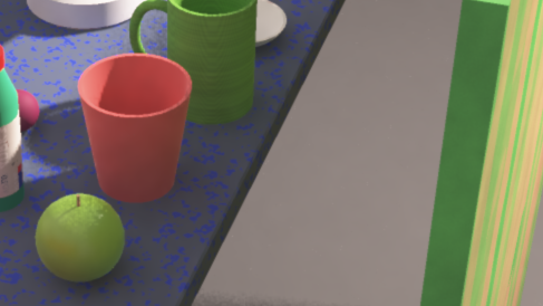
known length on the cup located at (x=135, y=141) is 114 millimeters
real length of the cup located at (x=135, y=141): 114 millimeters.
